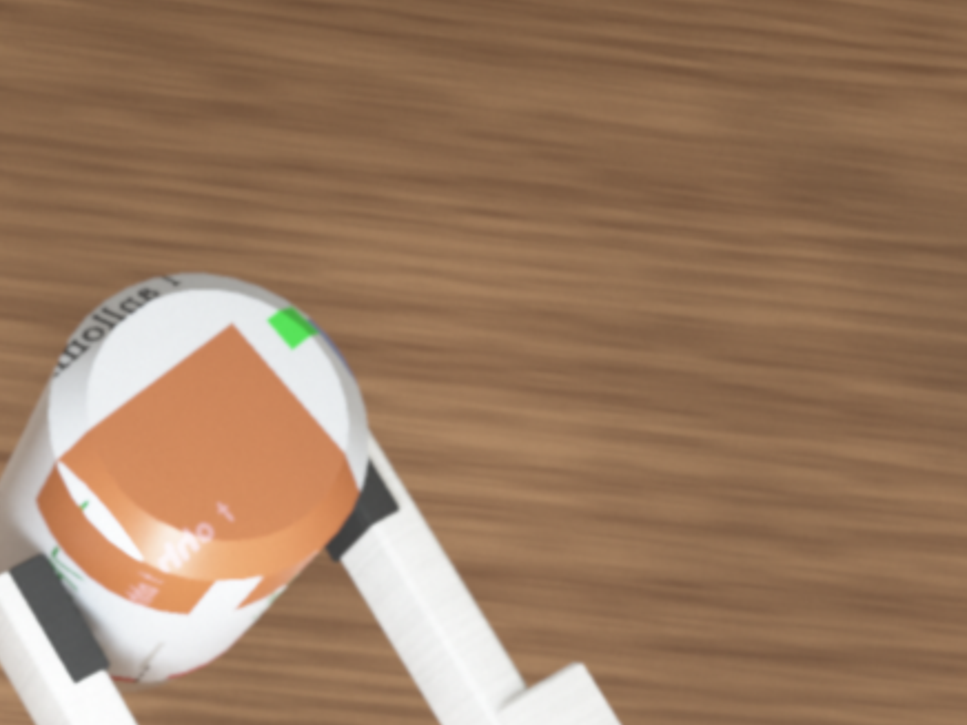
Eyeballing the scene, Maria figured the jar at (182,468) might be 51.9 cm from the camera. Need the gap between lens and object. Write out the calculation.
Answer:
Real size ≈ 5.9 cm
Endpoints: (53, 371), (297, 573)
Size in pixels = √((297 - 53)² + (573 - 371)²) = 317 px
Focal length ≈ 2390 px
Distance from the camera = focal length × real size / size in pixels = 2390 × 5.9 / 317 = 44.5 cm
